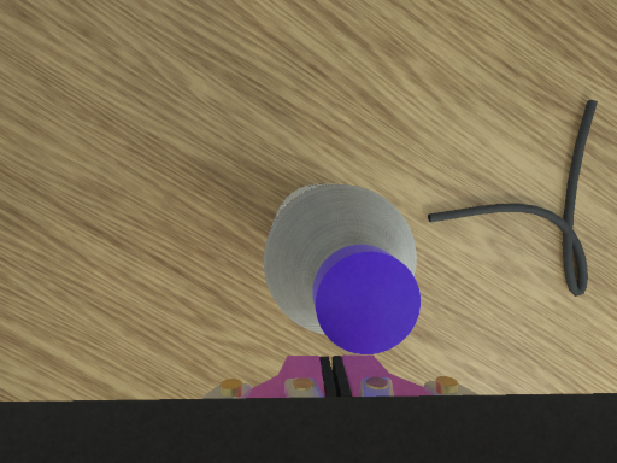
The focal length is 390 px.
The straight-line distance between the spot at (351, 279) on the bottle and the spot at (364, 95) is 22 centimeters.
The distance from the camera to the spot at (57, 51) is 27.9 centimeters.
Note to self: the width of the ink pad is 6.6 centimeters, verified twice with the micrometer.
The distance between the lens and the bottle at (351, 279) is 10.9 centimeters.
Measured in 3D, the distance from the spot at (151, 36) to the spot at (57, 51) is 6.7 centimeters.
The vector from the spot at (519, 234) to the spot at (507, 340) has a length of 8.9 centimeters.
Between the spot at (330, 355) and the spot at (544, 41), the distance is 29.3 centimeters.
